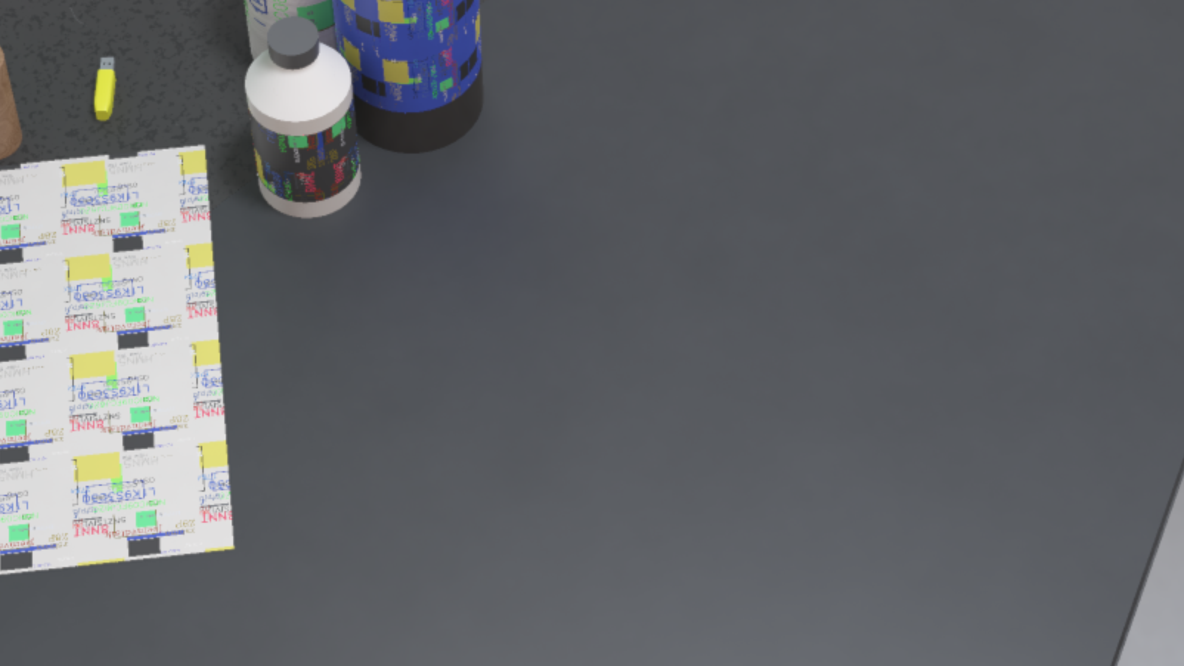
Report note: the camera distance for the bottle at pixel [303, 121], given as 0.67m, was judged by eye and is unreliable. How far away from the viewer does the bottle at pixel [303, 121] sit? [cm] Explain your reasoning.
Physical span: about 6.1 cm
Edge pixels: (250, 122), (353, 111)
Span in the image = sqrt((353 - 250)^2 + (122 - 111)^2) = 104 px
Focal length: about 3340 px
Depth = focal length * physical span / span in the image = 3340 * 6.1 / 104 = 195.9 cm
